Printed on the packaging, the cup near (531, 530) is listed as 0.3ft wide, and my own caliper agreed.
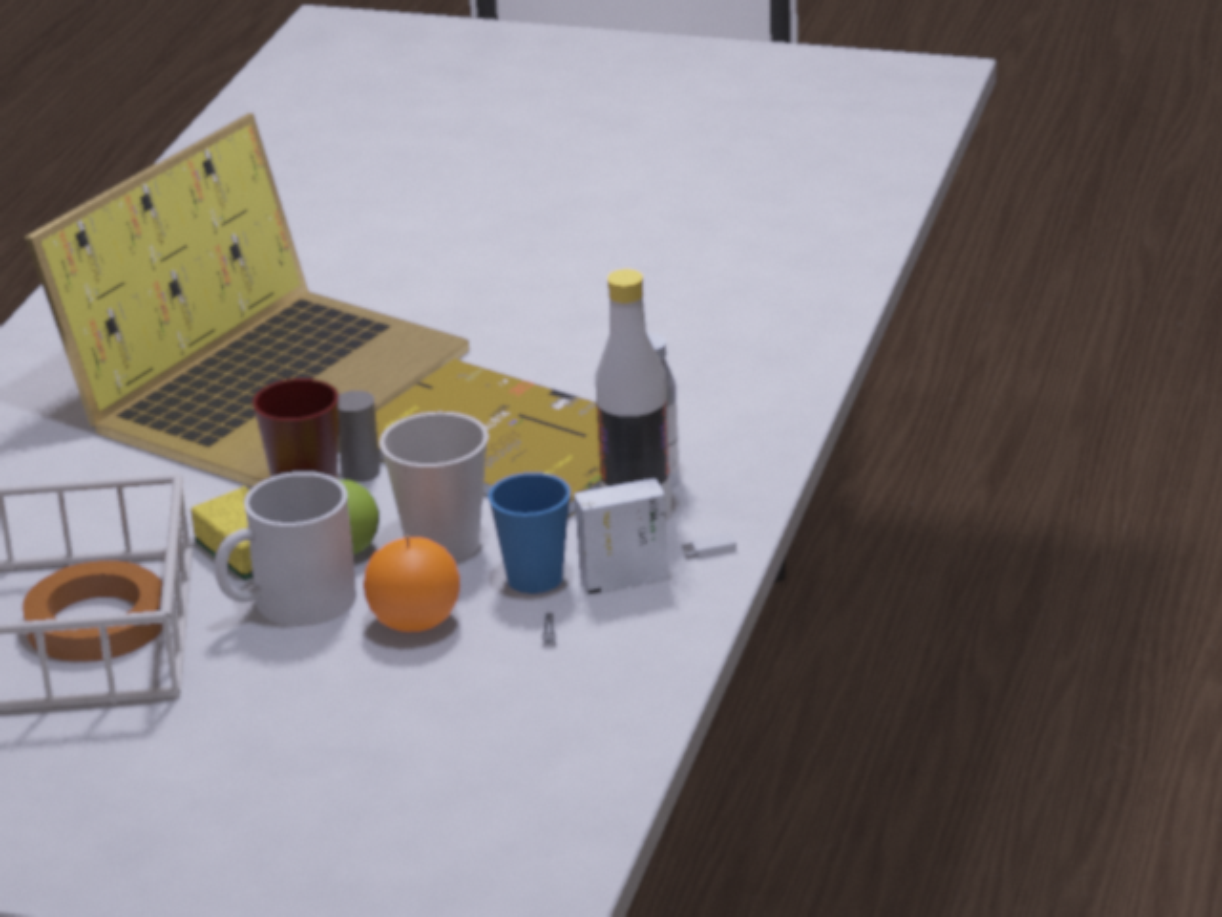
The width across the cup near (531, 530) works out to 0.3ft.
